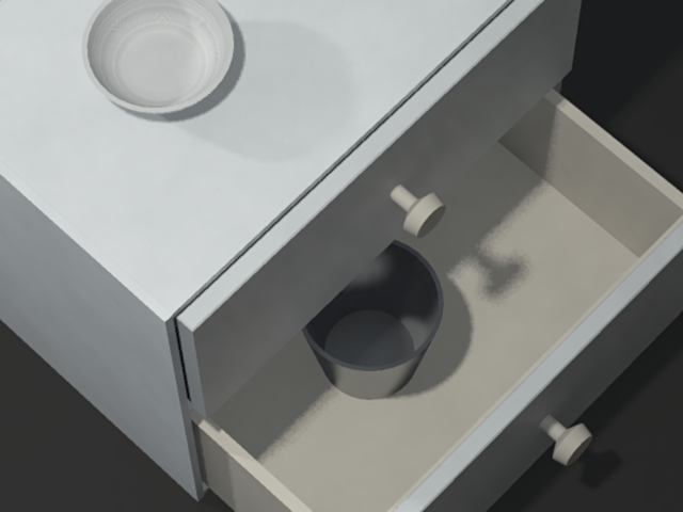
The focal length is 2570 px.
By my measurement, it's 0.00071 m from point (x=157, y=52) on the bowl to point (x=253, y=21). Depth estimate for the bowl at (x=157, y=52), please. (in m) About 1.41 m.
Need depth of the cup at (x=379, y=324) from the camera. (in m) About 1.64 m.
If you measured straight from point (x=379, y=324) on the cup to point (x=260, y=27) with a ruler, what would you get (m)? About 0.29 m.
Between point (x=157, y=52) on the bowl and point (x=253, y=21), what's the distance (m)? Roughly 0.06 m. The 0.00071 m figure must have the wrong number or unit.
